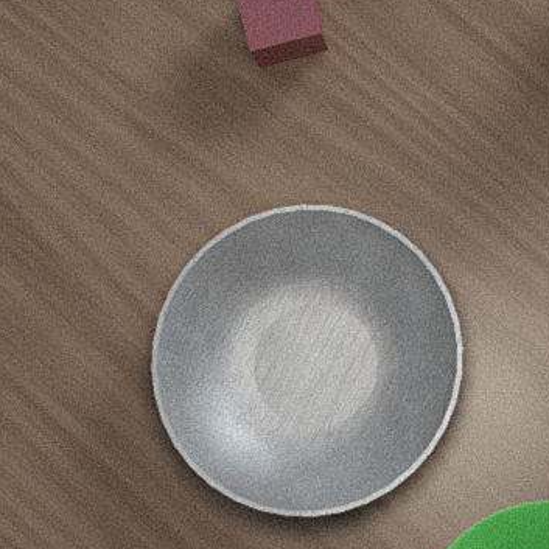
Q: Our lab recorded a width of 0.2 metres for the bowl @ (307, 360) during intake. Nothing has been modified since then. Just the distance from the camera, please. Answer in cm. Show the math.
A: True span = 20.0 cm, as given
Opposite edges: (153, 360), (461, 360)
Span in the image = 461 - 153 = 308 px
Focal length ≈ 2200 px
Distance from the camera = focal length × true span / span in the image = 2200 × 20.0 / 308 = 142.9 cm
